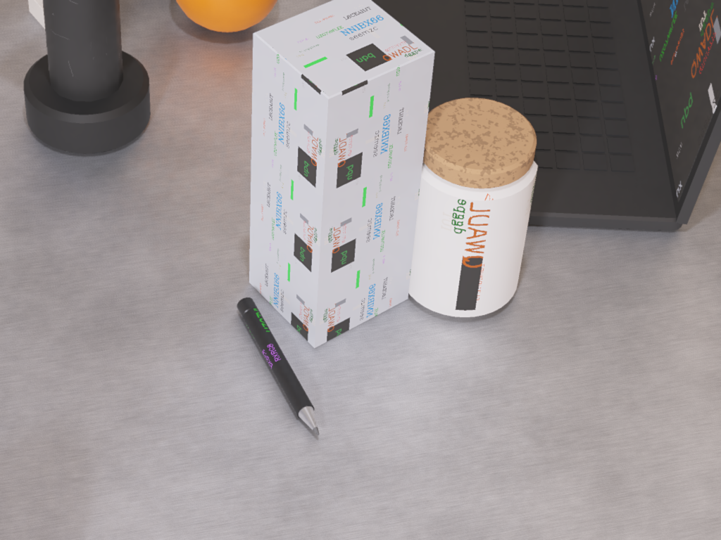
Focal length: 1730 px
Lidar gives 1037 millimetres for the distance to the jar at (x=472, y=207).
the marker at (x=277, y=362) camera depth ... 1061 millimetres
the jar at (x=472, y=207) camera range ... 1037 millimetres
